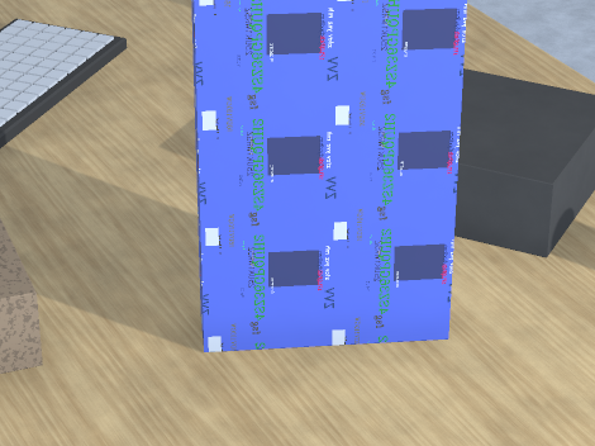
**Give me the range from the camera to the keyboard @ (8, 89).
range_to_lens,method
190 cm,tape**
190 cm.

